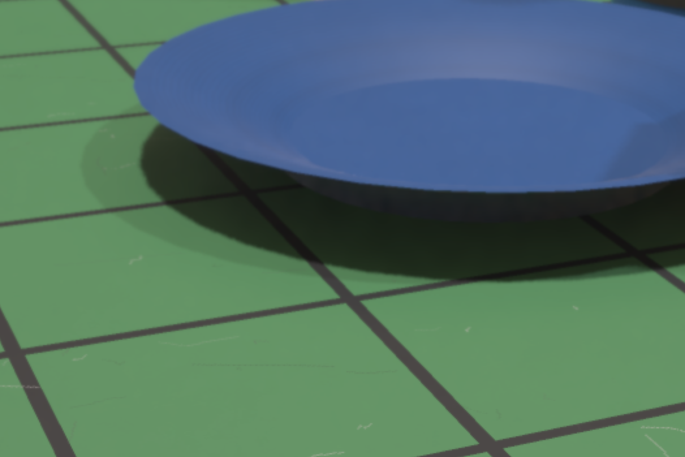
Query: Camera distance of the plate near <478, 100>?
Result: roughly 41 cm
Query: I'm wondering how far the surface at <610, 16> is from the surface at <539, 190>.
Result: roughly 13.4 cm
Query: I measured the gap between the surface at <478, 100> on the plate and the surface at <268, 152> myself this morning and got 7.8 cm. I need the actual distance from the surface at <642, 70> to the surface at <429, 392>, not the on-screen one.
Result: roughly 16 cm
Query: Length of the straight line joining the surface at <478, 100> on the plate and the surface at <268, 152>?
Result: 7.8 cm
